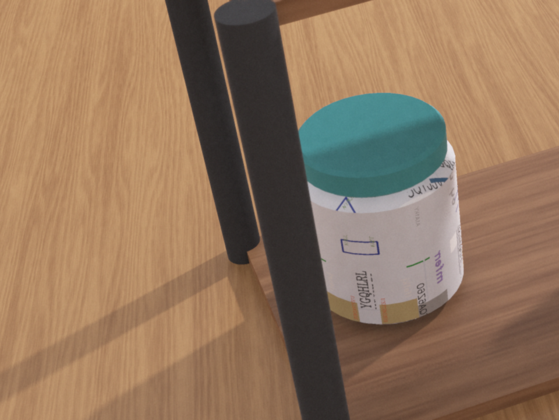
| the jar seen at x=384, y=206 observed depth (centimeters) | 49.5 |
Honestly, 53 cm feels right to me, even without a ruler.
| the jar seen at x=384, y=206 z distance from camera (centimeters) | 49.5 |
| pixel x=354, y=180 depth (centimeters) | 49 |
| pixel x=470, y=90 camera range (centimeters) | 73.2 |
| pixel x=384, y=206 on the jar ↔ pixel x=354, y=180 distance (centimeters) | 1.9 |
